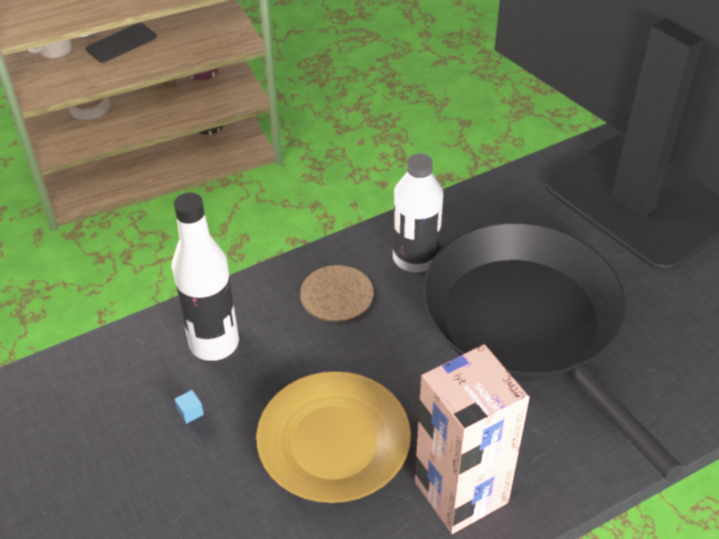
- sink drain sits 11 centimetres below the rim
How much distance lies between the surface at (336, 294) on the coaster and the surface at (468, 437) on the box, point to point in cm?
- Around 38.9 centimetres, point to point.
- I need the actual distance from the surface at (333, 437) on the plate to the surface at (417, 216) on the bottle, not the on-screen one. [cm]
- Roughly 28.5 centimetres.
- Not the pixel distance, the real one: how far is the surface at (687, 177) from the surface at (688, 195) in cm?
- Somewhere around 3.6 centimetres.
